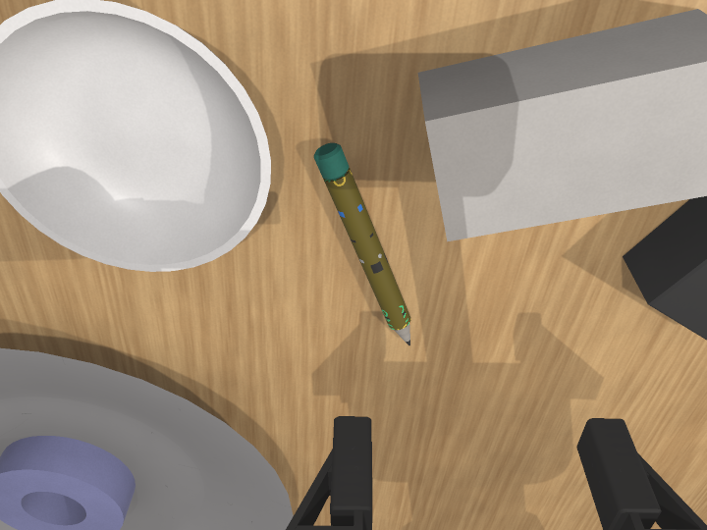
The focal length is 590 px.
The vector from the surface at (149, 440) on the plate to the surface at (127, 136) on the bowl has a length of 6.5 inches.
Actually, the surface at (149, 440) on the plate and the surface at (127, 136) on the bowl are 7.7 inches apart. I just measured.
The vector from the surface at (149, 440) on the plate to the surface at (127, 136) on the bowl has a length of 7.7 inches.
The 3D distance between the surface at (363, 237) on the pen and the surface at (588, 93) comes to 4.1 inches.
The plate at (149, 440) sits 13.6 inches from the camera.
